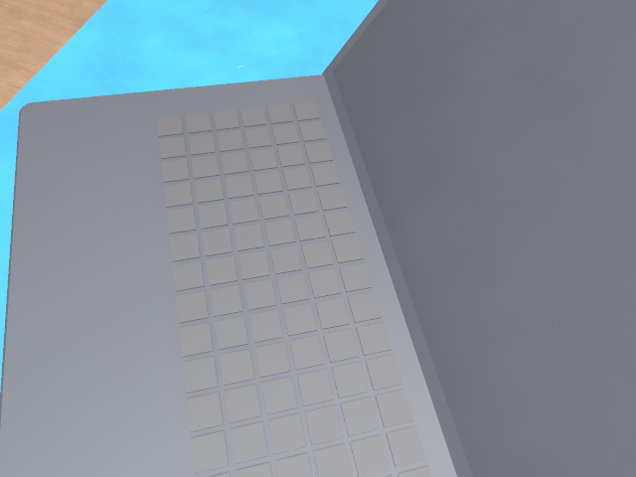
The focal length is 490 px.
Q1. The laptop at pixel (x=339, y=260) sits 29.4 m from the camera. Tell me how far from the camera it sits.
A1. About 29.4 centimeters, going by the photo. Is 29.4 m a typo?

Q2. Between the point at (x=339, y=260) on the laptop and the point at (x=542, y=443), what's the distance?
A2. 14 centimeters

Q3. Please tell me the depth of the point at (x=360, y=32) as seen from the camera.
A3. 34.1 centimeters

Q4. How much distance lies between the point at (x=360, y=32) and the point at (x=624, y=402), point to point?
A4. 27.2 centimeters

